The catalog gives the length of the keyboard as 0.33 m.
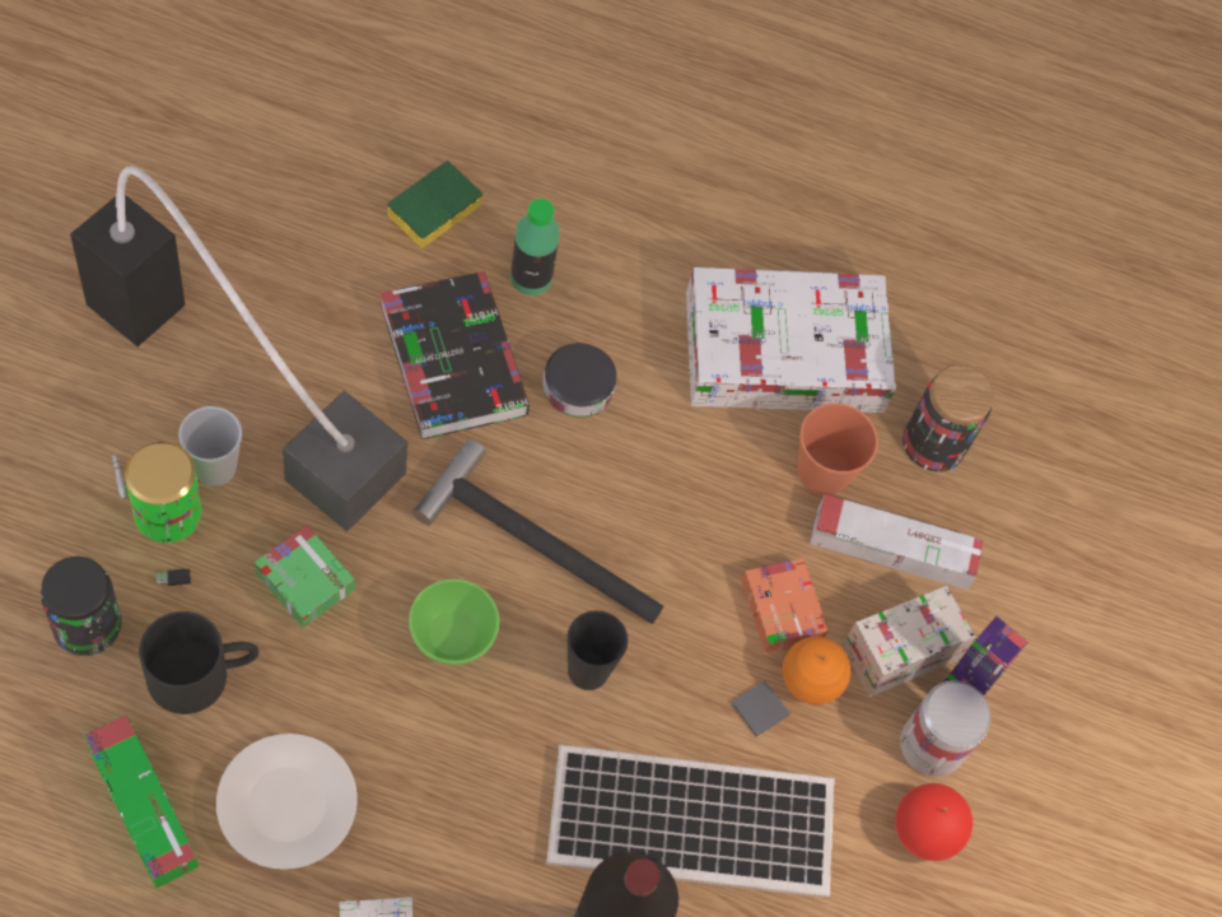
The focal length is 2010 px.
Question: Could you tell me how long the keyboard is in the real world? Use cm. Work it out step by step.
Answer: True size = 33.0 cm (from the question)
So the length is 33.0 cm.
